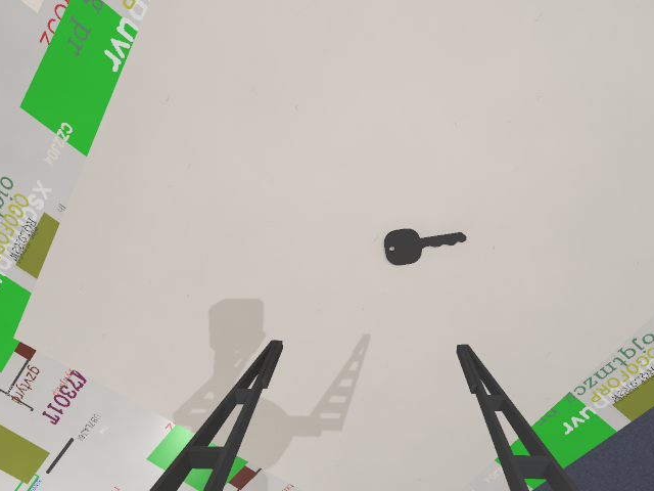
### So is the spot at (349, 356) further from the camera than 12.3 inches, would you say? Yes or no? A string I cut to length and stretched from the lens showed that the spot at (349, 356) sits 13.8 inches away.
yes

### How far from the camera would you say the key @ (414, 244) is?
11.8 inches

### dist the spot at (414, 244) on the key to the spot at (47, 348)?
15.5 inches

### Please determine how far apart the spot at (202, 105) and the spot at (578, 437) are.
19.3 inches

